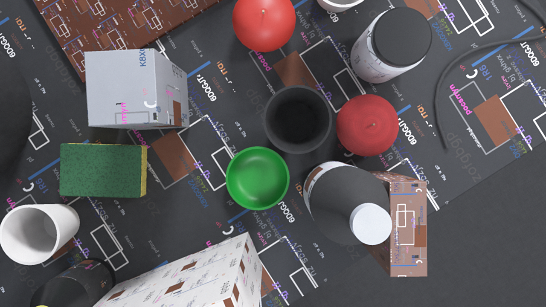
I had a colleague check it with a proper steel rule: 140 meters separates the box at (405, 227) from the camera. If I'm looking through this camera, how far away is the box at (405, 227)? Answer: About 0.53 meters, going by the photo. Is 140 meters a typo?
